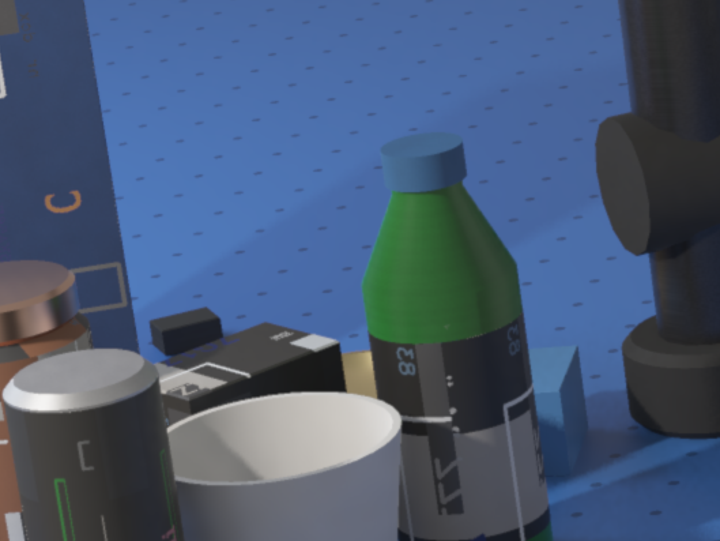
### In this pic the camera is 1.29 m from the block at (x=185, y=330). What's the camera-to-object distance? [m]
1.29 m

